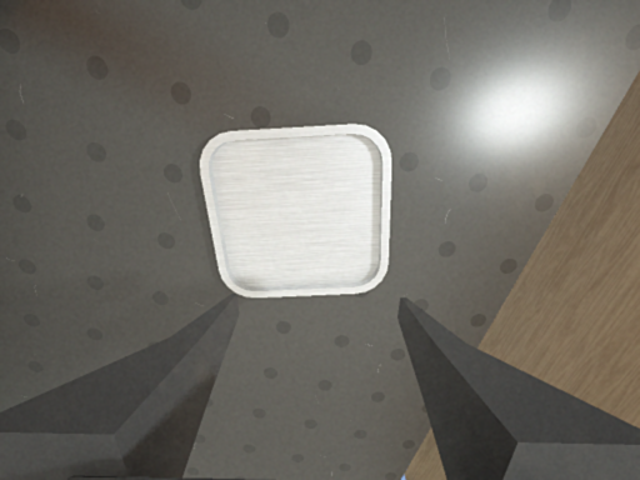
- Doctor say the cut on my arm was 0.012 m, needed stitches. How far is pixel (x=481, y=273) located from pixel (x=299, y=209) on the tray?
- That's roughly 0.166 m.
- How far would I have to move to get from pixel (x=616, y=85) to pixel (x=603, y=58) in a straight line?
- Estimated: 0.022 m.
